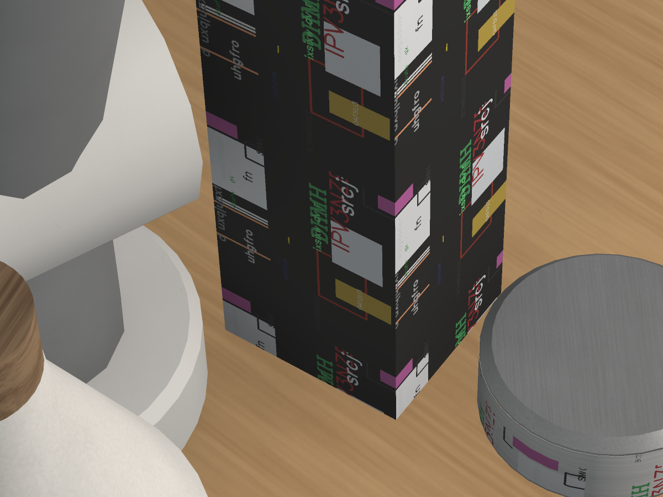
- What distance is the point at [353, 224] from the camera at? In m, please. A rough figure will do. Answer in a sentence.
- Seen from the camera, the point at [353, 224] lies at a depth of 0.75 m.
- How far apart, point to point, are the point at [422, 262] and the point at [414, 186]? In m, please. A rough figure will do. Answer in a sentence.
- A straight line from the point at [422, 262] to the point at [414, 186] would be 0.04 m long.
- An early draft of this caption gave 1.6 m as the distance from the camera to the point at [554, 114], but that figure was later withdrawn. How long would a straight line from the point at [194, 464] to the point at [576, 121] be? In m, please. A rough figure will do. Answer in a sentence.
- A straight line from the point at [194, 464] to the point at [576, 121] would be 0.21 m long.
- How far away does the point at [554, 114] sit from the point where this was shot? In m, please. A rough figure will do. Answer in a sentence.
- Along the camera's viewing axis, the point at [554, 114] is 0.9 m out.
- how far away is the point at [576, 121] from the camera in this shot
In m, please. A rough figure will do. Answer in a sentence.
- Measured from the camera, the point at [576, 121] is 0.9 m away.
